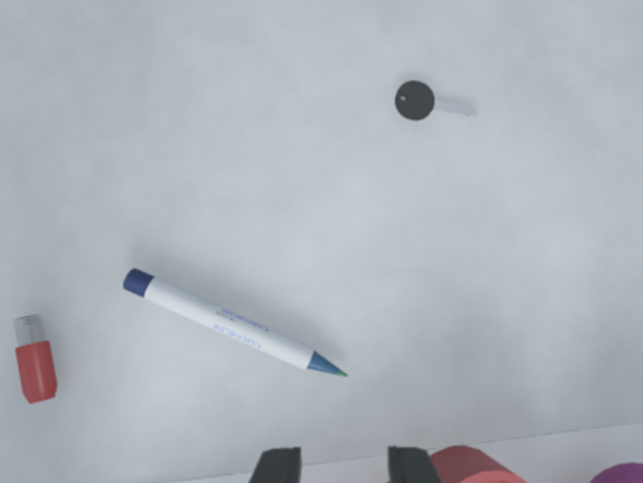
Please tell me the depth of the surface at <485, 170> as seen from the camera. 12.8 inches
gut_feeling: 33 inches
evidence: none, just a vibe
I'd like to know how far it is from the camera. 12.8 inches
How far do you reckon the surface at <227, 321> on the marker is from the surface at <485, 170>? 7.3 inches
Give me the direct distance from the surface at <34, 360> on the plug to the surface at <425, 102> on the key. 10.6 inches
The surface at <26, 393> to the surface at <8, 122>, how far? 6.1 inches
